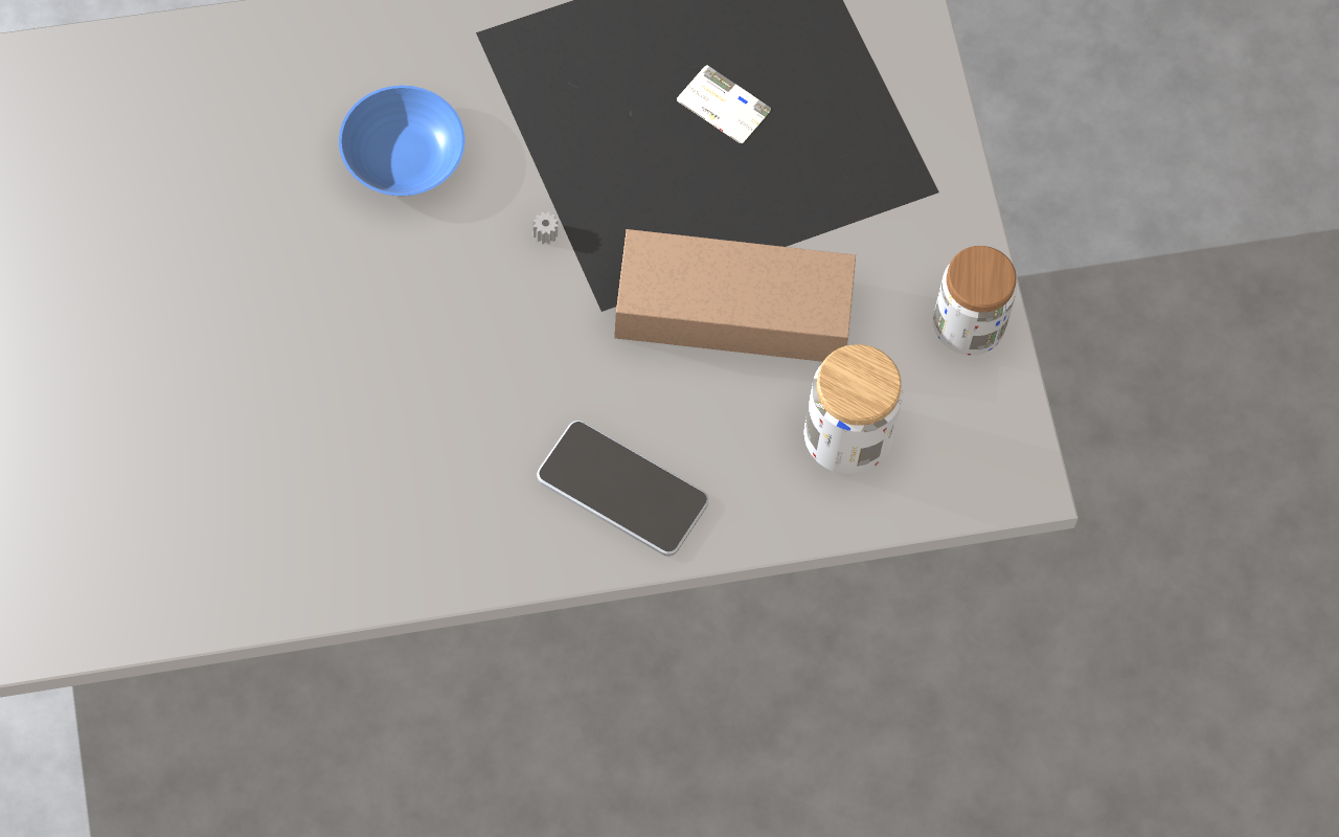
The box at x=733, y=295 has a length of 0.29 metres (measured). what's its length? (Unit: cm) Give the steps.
True size = 29.0 cm, as given
Answer: 29.0 cm
